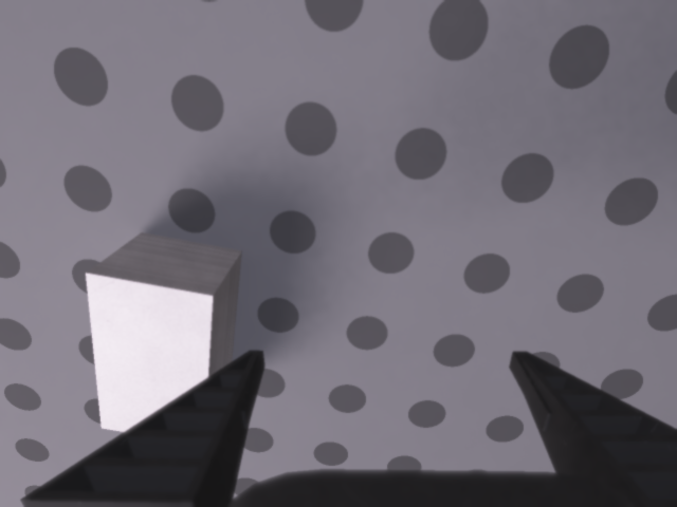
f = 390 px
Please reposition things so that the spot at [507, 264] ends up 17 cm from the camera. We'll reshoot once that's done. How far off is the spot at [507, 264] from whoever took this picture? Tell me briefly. The camera is separated from the spot at [507, 264] by 14.3 cm.
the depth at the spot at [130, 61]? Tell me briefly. In camera coordinates, the spot at [130, 61] has a depth of 12 cm.
